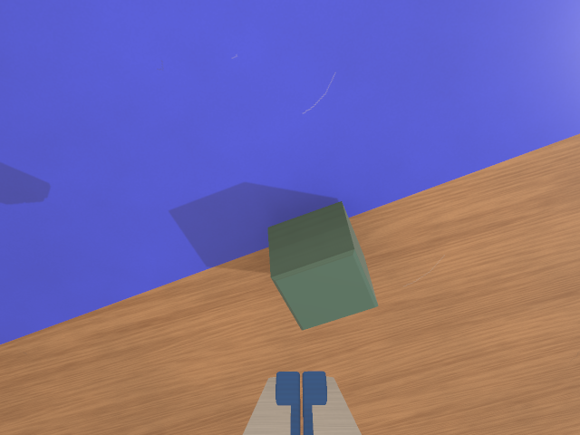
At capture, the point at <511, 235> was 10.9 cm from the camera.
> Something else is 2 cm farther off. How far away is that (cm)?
12.9 cm
